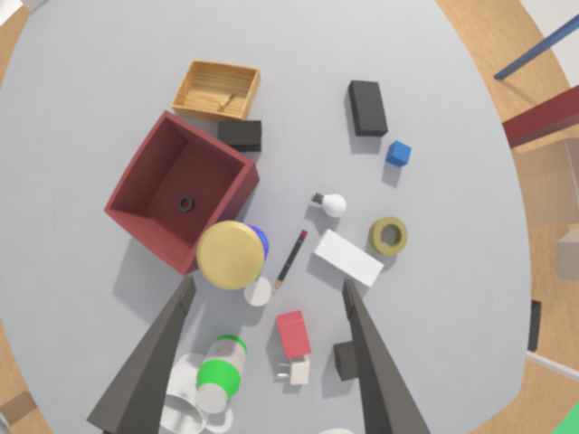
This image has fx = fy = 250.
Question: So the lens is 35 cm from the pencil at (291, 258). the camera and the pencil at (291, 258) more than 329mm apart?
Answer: yep

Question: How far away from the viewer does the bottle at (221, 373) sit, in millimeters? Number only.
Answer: 241

